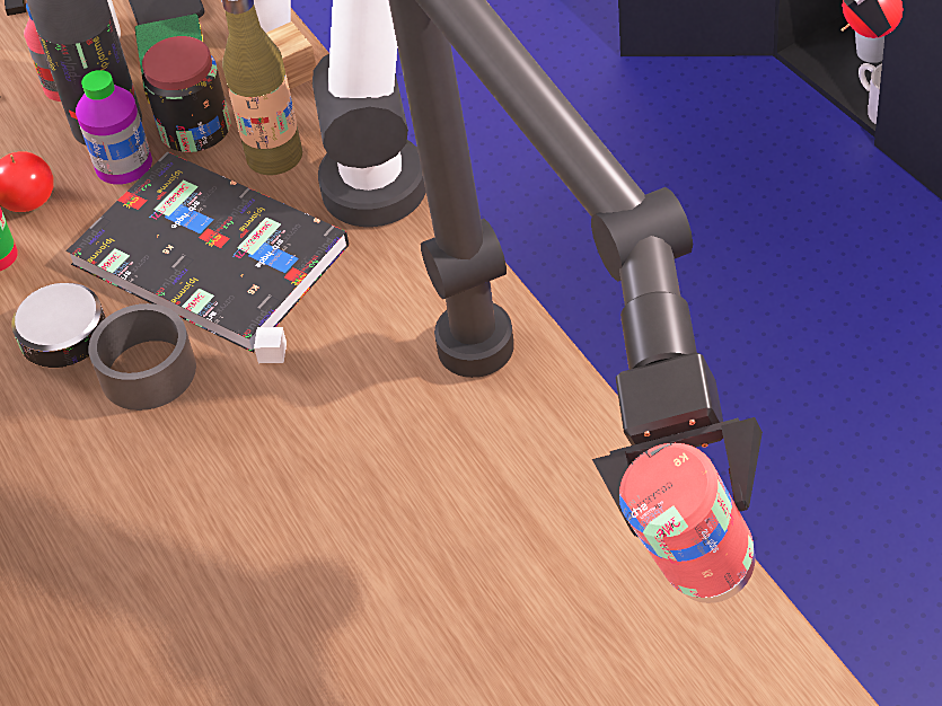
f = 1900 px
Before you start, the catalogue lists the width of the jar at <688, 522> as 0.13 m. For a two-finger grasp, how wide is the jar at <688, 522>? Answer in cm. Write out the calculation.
Physical size = 13.0 cm (from the question)
Answer: 13.0 cm
